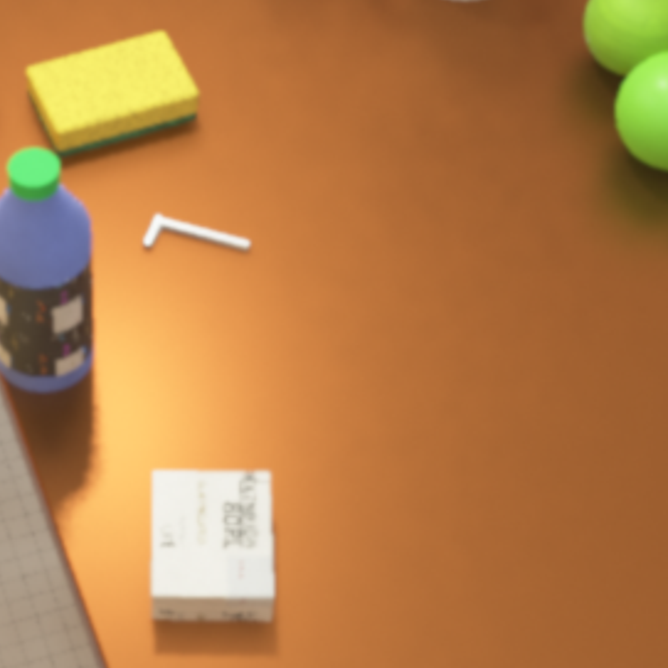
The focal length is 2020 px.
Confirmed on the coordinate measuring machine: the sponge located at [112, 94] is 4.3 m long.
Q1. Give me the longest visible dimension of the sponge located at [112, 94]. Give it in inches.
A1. I think there's been a mix-up: it looks like 4.3 in, not 4.3 m.

